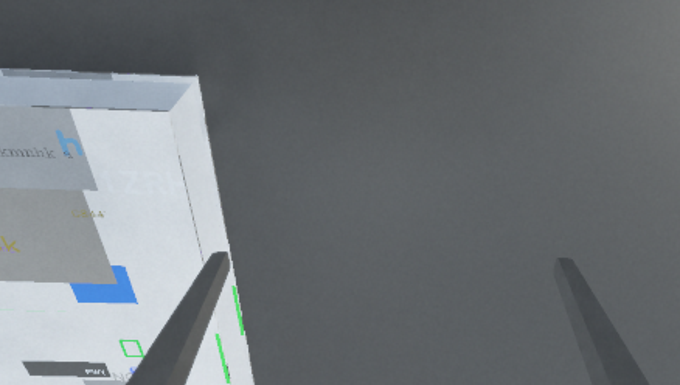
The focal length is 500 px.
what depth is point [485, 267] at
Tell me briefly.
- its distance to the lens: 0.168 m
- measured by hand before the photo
No need to estimate: it's 0.168 m.
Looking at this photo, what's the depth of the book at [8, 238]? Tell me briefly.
0.146 m.
